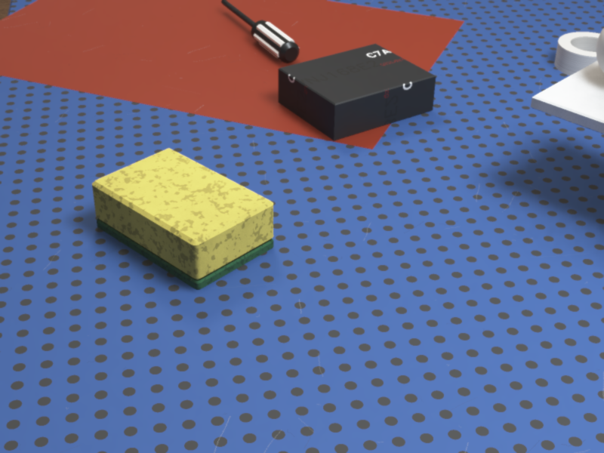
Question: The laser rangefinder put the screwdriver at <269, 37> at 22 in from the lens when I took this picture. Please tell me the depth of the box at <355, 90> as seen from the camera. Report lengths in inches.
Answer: It's 18.8 in away.

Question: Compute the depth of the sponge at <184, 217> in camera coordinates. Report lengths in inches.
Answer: Depth: 14.7 in.

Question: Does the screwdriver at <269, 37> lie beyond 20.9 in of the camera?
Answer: Yes

